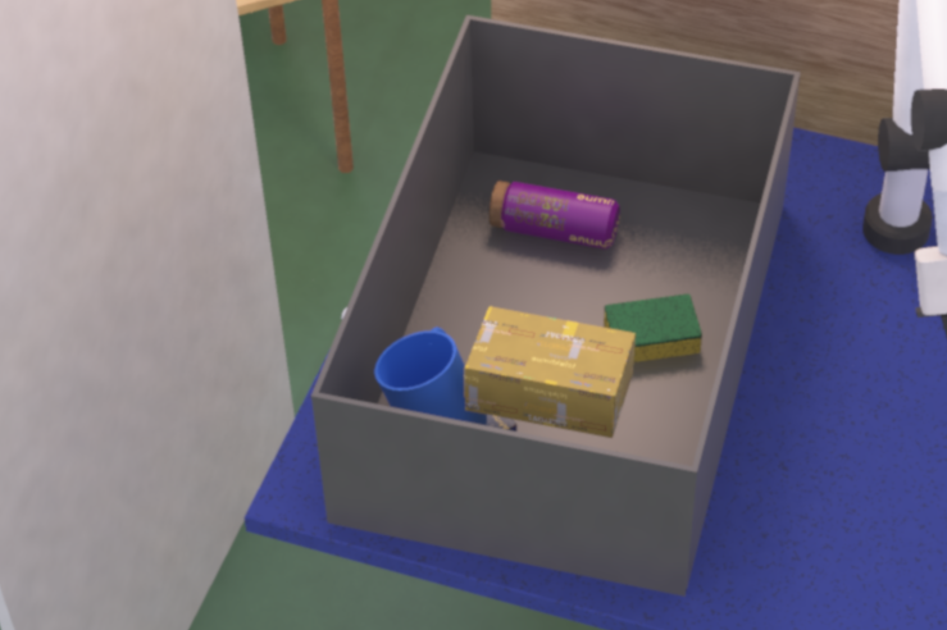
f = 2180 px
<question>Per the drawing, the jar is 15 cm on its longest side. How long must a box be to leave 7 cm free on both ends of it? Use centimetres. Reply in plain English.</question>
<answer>That comes to 29 cm.</answer>
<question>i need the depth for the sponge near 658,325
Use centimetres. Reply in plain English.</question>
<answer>The z-distance from the camera to the sponge near 658,325 is 246 cm.</answer>
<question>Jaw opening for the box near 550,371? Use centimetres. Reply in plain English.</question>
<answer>The true width of the box near 550,371 is 11 cm.</answer>
